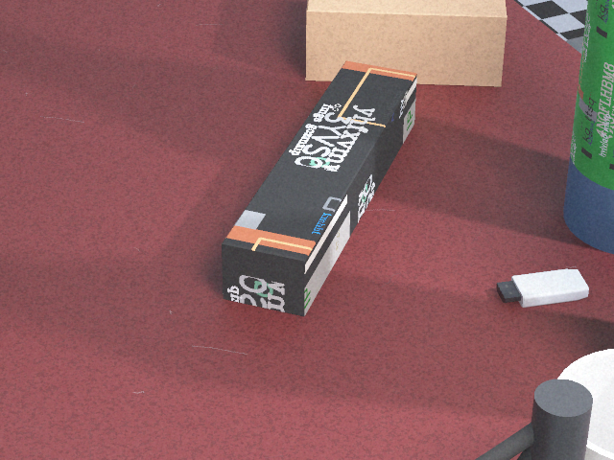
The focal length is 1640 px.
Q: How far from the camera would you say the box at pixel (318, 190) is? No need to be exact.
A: The box at pixel (318, 190) sits about 0.87m away.
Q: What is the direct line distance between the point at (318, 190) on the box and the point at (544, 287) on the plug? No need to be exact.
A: 0.13m
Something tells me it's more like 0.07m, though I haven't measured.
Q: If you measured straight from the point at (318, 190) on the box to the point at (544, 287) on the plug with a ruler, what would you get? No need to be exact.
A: The distance is about 0.13m.
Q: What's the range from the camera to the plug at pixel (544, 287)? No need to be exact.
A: Maybe 0.85m.
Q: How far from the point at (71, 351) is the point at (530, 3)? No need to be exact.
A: Roughly 2.21m in a straight line.
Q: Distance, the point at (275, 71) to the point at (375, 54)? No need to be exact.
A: Around 0.07m.
